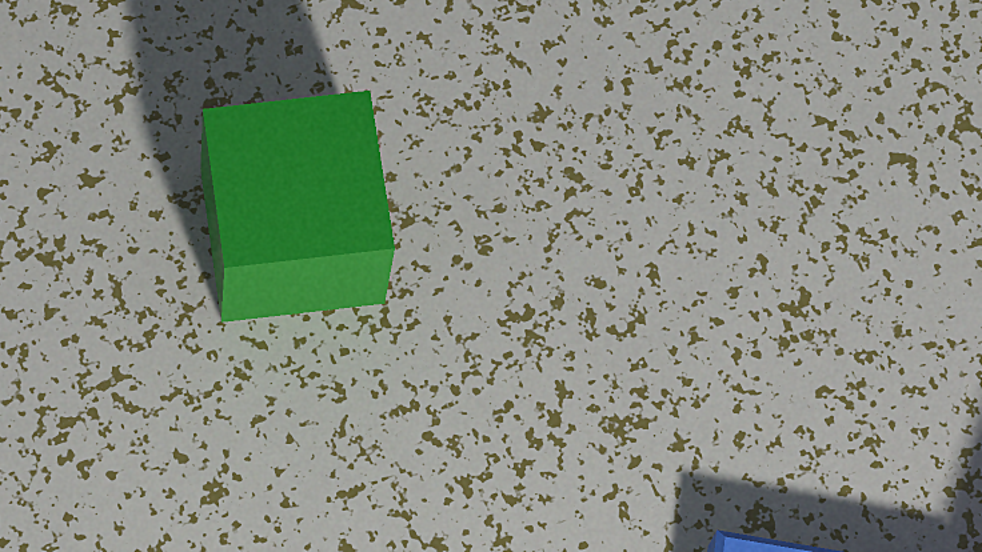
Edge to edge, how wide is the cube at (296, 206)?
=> Roughly 3.4 cm.
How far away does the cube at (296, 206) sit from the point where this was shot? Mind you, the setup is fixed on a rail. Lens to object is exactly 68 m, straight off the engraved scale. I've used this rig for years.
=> About 68.4 cm, going by the photo. Is 68 m a typo?
